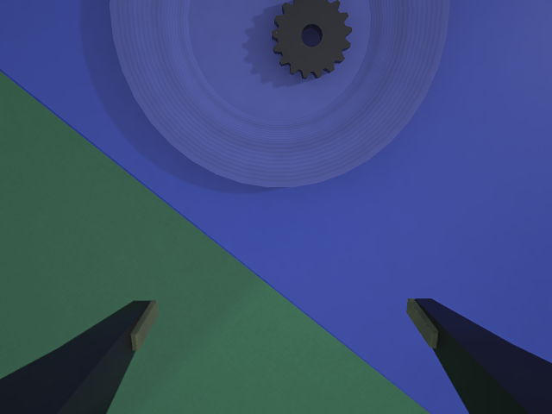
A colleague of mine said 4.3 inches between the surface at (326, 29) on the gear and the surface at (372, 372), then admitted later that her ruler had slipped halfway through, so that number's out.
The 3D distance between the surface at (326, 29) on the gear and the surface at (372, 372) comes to 56.4 inches.
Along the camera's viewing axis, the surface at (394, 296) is 10.6 inches out.
